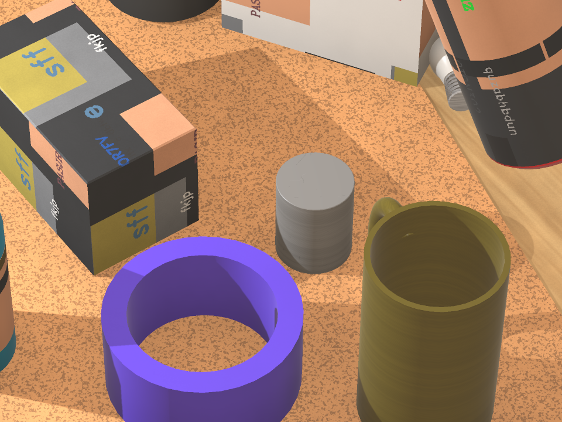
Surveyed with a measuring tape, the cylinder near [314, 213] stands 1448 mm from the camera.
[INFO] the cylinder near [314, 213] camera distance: 1448 mm
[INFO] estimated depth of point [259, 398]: 1381 mm
